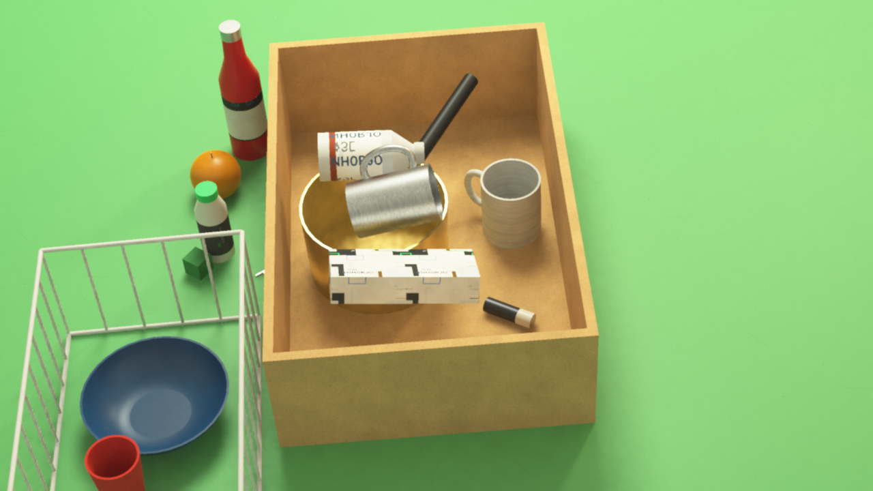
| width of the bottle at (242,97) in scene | 6 cm |
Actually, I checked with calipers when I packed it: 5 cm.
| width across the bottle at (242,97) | 5 cm |
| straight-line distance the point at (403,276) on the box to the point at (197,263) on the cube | 31 cm |
